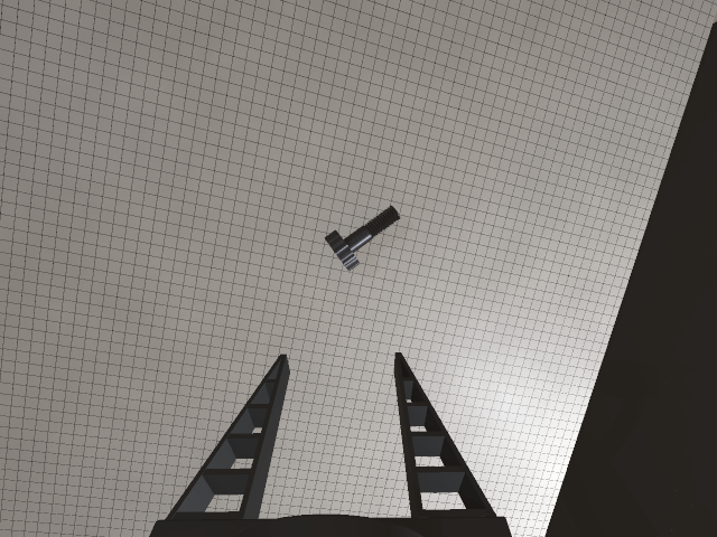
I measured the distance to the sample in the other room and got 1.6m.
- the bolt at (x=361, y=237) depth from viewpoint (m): 0.27
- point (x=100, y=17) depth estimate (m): 0.25
